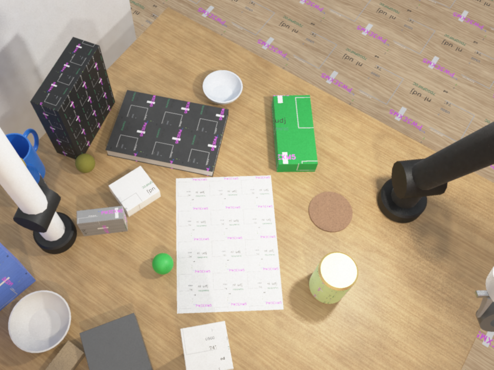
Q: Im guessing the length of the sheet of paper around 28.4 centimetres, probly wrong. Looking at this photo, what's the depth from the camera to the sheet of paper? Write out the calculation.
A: Actual size ~ 29.3 cm
Edge pixels: (226, 177), (230, 311)
Apparent size = sqrt((230 - 226)**2 + (311 - 177)**2) = 134 px
Focal length ~ 540 px
Distance = focal length * actual size / apparent size = 540 * 29.3 / 134 = 118.1 cm
